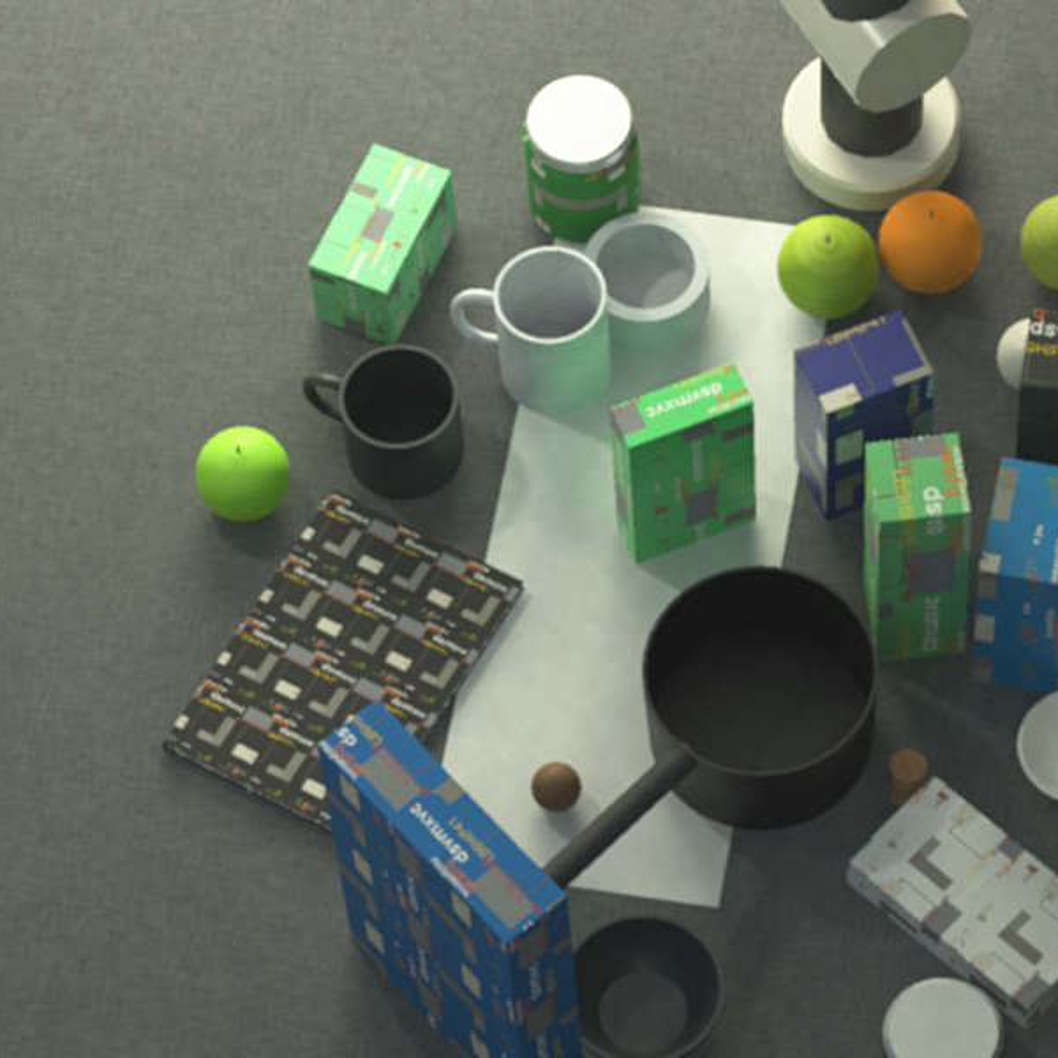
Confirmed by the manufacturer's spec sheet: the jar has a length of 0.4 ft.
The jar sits 12.5 ft from the camera.
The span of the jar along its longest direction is 0.4 ft.
